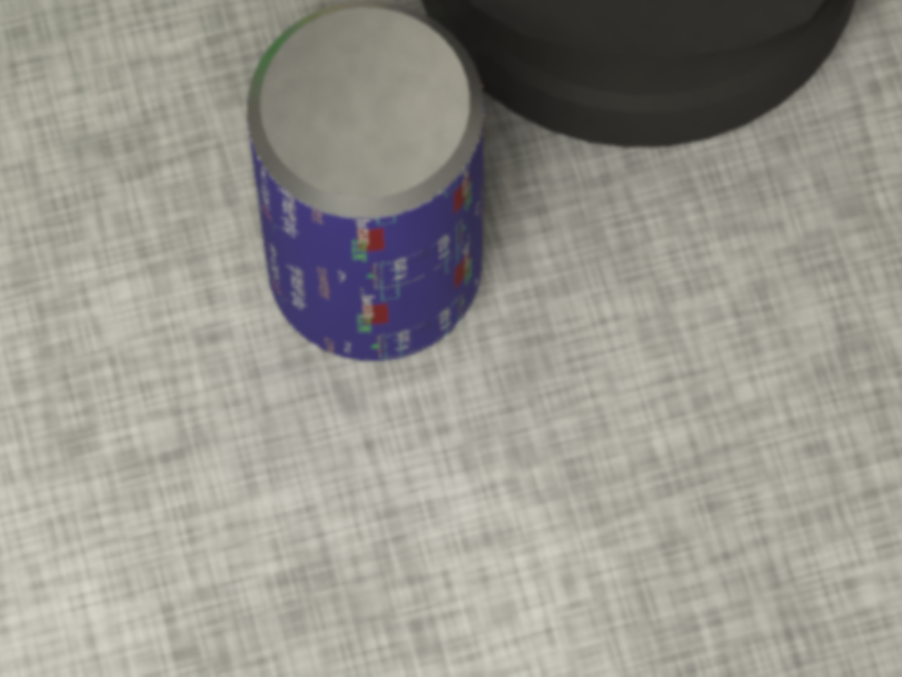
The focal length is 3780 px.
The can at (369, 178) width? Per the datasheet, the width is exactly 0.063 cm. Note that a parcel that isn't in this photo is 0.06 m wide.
That 0.063 cm doesn't fit this picture. I'd estimate 0.063 m.
